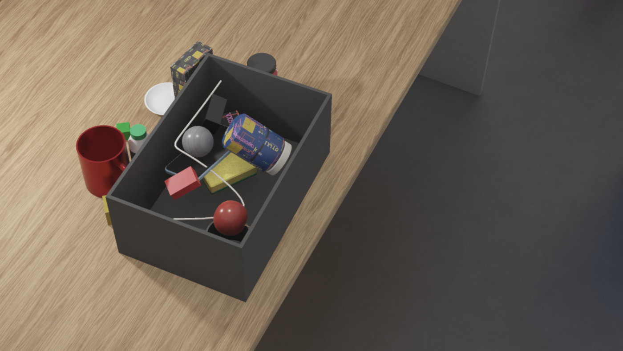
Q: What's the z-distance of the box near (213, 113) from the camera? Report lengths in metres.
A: 1.95 metres
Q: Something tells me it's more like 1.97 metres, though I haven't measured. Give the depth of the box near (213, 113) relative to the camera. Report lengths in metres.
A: 1.95 metres
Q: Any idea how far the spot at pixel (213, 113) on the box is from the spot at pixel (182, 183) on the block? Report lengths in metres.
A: 0.17 metres
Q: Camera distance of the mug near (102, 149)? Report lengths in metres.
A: 2.02 metres
